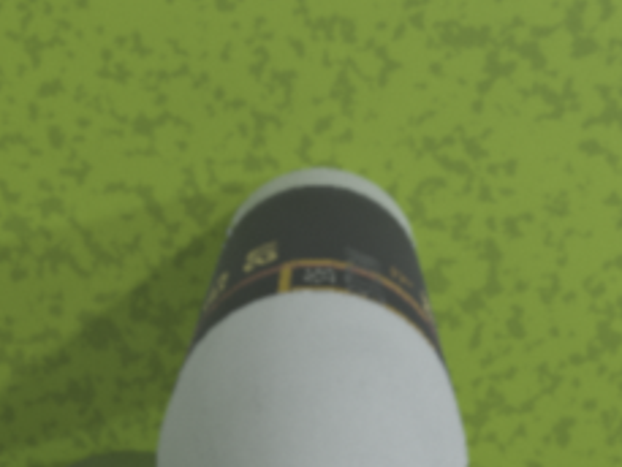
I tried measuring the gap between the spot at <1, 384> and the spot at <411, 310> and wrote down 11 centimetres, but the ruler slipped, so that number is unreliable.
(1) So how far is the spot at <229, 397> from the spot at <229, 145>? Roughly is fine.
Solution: 11 centimetres
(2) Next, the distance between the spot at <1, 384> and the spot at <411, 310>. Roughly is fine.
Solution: 13 centimetres
